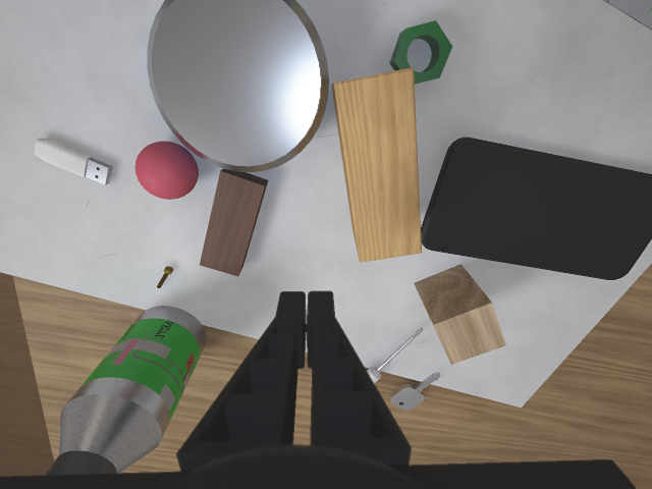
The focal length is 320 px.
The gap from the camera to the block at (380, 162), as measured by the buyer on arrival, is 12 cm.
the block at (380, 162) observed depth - 12 cm.
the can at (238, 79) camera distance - 11.6 cm.
